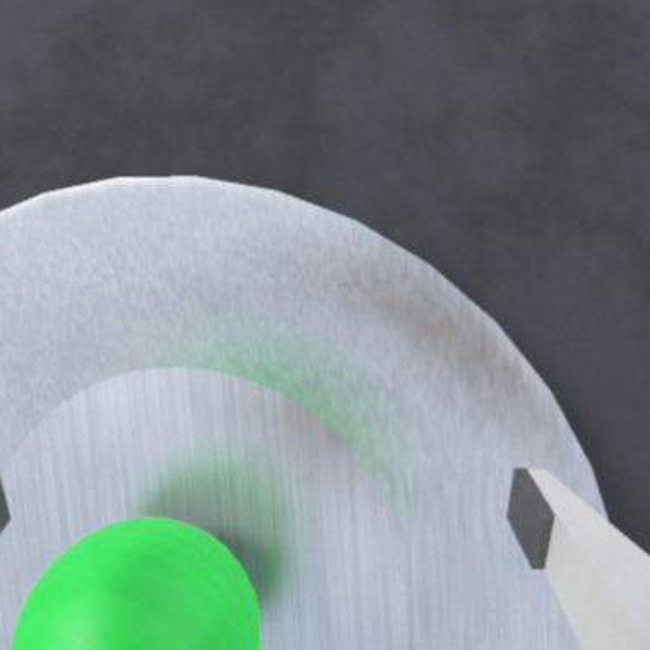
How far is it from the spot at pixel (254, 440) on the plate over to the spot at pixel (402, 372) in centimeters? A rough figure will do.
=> 5
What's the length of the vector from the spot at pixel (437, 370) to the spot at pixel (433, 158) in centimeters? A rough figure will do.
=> 6
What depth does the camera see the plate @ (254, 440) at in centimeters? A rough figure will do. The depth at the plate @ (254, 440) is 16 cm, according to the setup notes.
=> 16
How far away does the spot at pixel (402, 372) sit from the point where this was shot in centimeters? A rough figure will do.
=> 14
